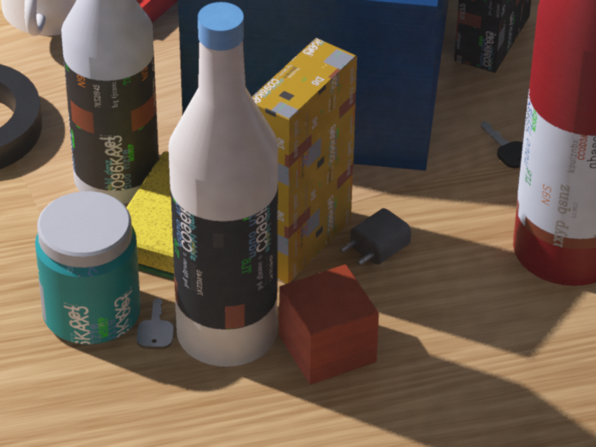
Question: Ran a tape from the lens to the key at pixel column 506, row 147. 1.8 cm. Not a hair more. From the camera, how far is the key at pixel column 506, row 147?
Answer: I think there's been a mix-up: it looks like 1.8m, not 1.8 cm.

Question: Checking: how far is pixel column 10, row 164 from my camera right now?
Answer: Roughly 1.79m from the viewpoint.

